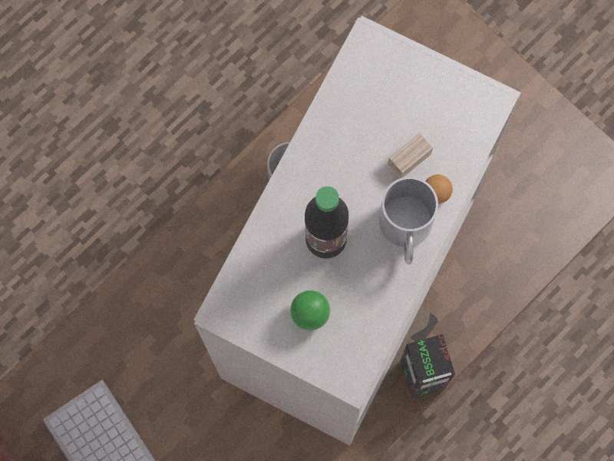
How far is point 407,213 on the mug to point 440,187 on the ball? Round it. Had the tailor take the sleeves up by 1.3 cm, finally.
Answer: 7 cm.
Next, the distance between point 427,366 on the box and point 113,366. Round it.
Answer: 60 cm.
